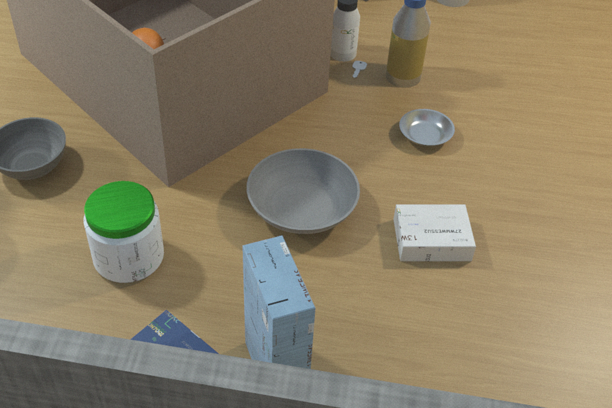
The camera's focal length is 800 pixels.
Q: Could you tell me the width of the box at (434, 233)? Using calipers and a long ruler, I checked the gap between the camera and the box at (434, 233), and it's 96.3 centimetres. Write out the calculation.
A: Distance from the camera = 96.3 cm (your figure)
Edges: (396, 233), (472, 232)
Size in pixels = sqrt((472 - 396)**2 + (233 - 232)**2) = 76 px
Real size = distance from the camera * size in pixels / focal length = 96.3 * 76 / 800 = 9.1 cm
